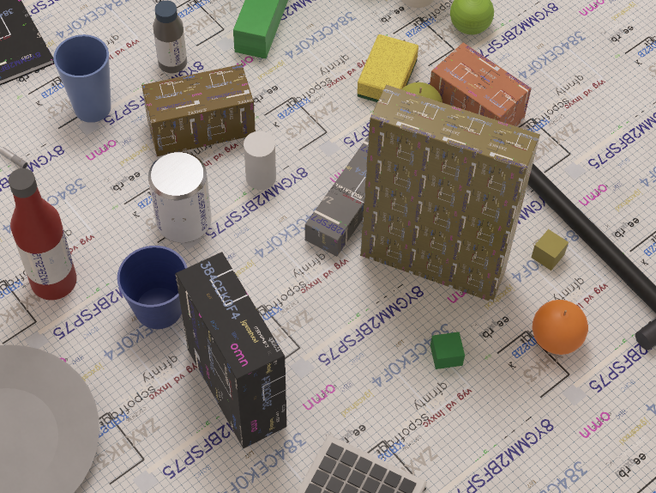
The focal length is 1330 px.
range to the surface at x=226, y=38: 1.92 m
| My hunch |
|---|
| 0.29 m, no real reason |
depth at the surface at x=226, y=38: 1.92 m
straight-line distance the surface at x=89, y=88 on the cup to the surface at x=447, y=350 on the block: 0.59 m
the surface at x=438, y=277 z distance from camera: 1.7 m
